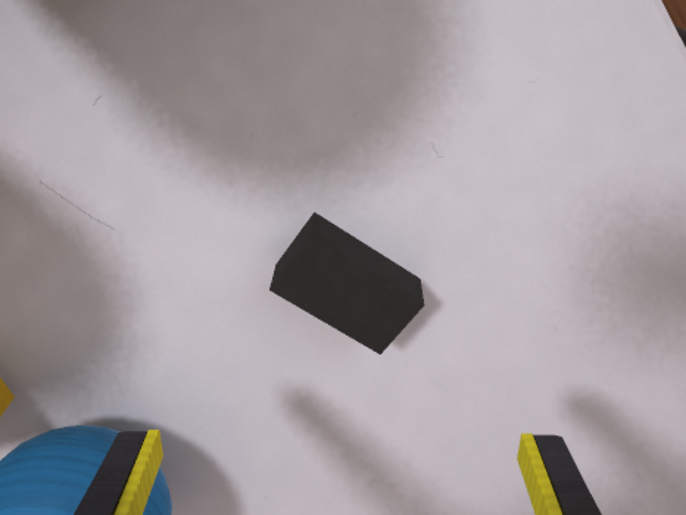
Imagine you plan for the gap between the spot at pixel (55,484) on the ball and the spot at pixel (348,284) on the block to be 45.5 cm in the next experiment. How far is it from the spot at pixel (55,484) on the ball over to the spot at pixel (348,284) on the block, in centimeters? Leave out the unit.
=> 9.4
